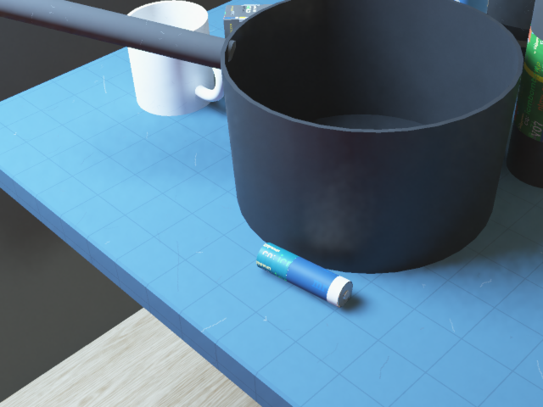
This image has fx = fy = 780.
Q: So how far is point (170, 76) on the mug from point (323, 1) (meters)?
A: 0.147 m.
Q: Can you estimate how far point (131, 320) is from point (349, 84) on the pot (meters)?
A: 0.832 m.
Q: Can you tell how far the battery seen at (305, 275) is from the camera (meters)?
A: 0.496 m.
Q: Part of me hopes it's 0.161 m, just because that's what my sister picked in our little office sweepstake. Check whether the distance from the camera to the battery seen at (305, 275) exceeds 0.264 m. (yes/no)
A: Yes.
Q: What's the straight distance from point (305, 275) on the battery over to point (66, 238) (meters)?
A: 0.203 m.
